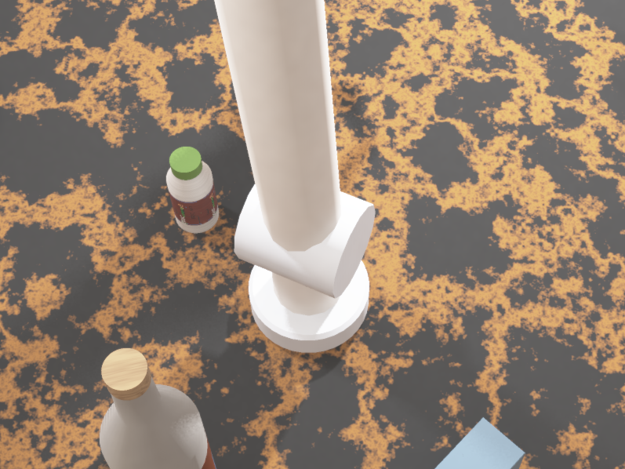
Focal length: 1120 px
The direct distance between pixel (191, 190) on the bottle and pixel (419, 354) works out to 0.268 m.
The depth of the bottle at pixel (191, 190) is 1.071 m.
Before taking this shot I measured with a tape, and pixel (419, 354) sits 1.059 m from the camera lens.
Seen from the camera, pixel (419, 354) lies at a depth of 1.059 m.
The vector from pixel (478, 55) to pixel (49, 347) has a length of 0.56 m.
